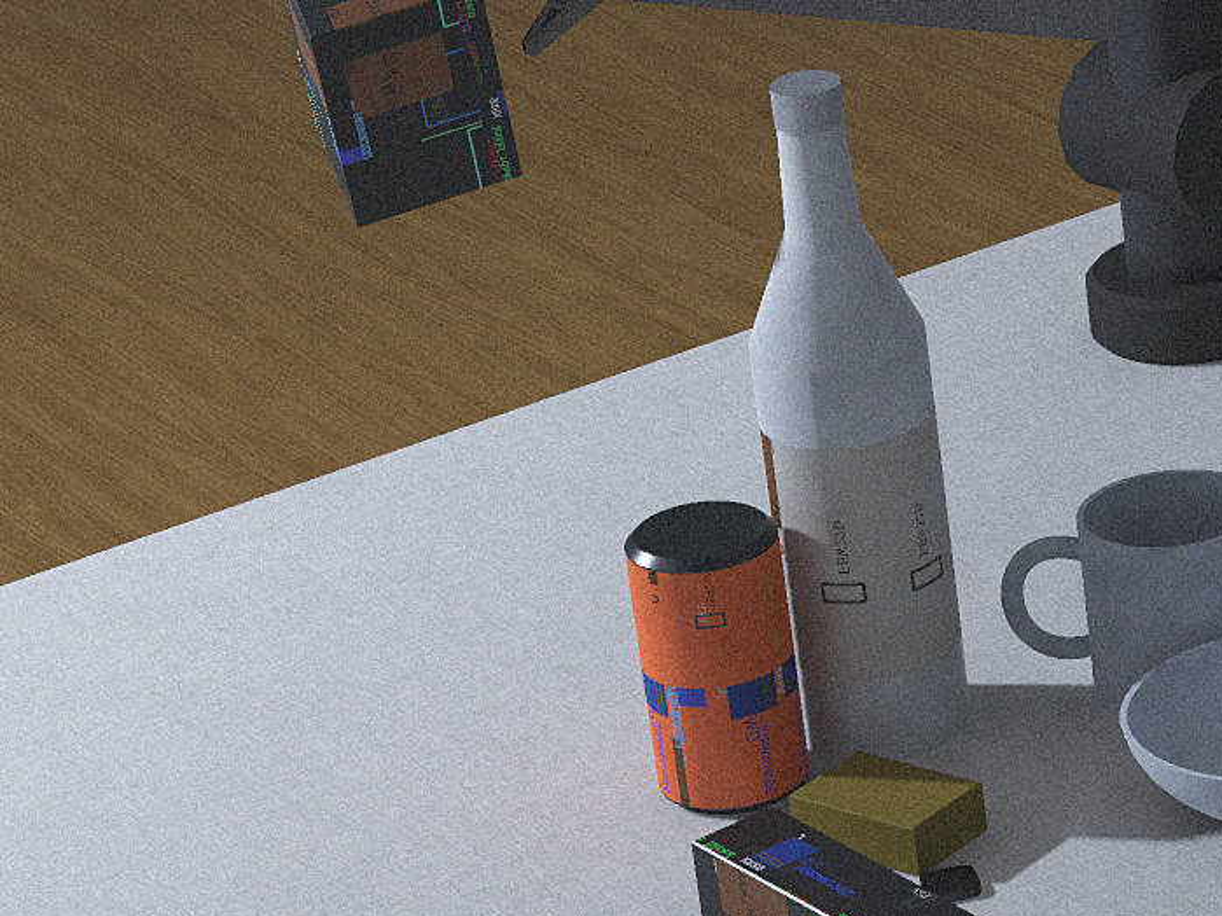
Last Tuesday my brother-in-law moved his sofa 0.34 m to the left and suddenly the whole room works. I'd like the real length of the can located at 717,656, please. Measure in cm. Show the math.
Depth ≈ 262.7 cm
Edge pixels: (695, 502), (740, 811)
Apparent span = √((740 - 695)² + (811 - 502)²) = 312 px
Focal length ≈ 6130 px
Physical span = depth · apparent span / focal length = 262.7 · 312 / 6130 = 13.4 cm
